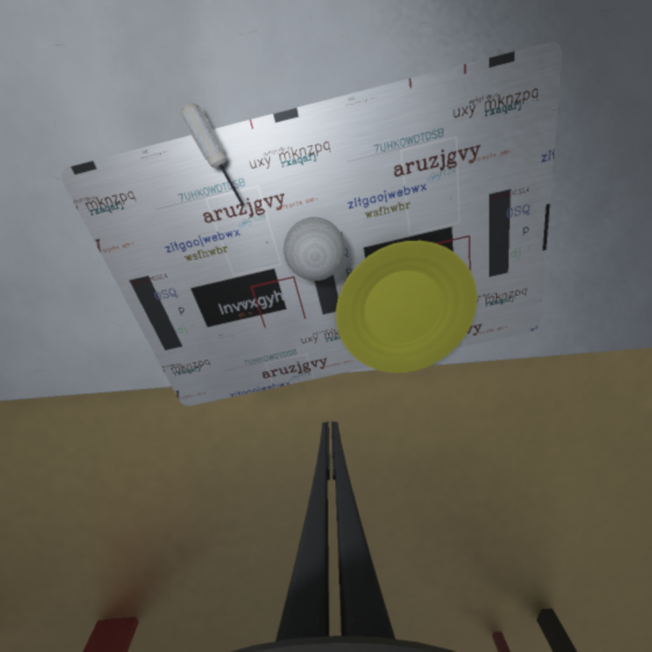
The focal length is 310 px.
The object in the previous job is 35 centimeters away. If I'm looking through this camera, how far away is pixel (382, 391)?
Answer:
~125.5 centimeters
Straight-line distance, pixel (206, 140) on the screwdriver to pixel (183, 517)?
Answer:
~173.9 centimeters
